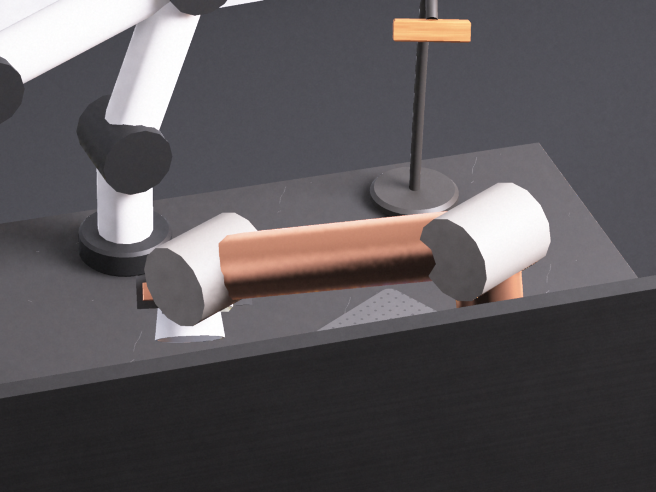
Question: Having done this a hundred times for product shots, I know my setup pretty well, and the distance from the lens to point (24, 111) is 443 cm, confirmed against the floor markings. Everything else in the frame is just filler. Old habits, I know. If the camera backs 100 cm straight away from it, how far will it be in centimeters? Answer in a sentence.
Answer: Going by the figure you gave, it's 543 cm.

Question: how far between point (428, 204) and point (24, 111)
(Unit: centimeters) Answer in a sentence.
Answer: The straight-line distance between point (428, 204) and point (24, 111) is 162 cm.

